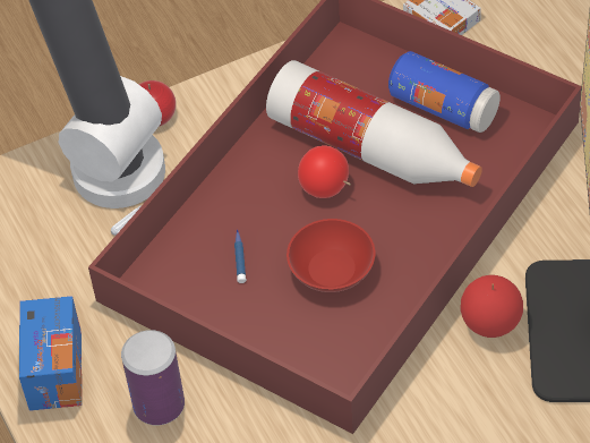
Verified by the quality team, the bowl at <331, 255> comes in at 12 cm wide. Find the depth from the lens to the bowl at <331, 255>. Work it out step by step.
Real span: about 12.0 cm (given)
Opposite edges: (287, 255), (374, 255)
Span in pixels = 374 - 287 = 87 px
Focal length: about 1860 px
Distance from the camera = focal length * real span / span in pixels = 1860 * 12.0 / 87 = 256.6 cm
